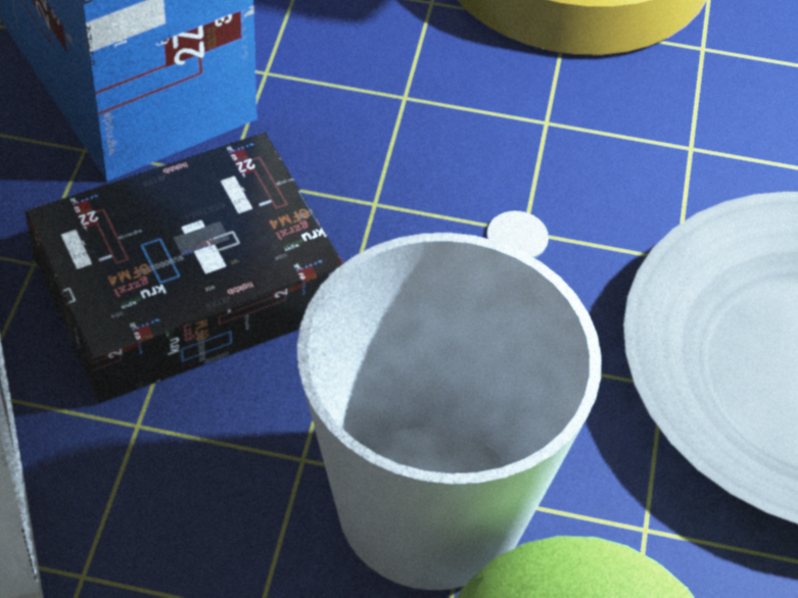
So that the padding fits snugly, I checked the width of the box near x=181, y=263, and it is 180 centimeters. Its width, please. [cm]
That 180 centimeters doesn't fit this picture. I'd estimate 9 centimeters.
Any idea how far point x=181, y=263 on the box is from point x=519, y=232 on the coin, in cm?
13 centimeters
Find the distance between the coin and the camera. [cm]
62 centimeters
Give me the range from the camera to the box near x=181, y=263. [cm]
57 centimeters
